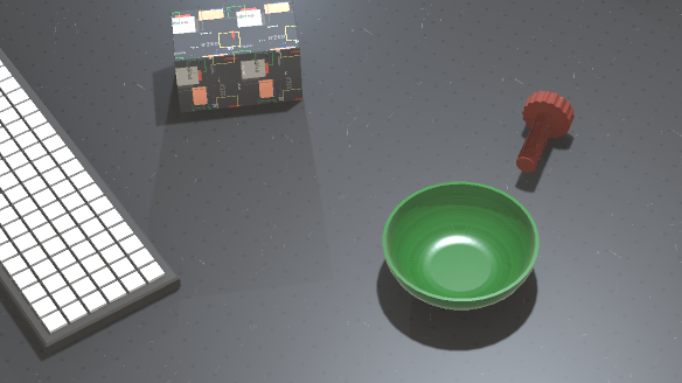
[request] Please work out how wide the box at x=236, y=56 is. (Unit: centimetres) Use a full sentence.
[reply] For the box at x=236, y=56, the width is 12 cm.
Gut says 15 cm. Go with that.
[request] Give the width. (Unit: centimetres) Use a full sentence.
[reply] Width-wise, the box at x=236, y=56 comes in at 12 cm.
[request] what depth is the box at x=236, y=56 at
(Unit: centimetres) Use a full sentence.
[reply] Relative to the camera, the box at x=236, y=56 sits at a depth of 179 cm.
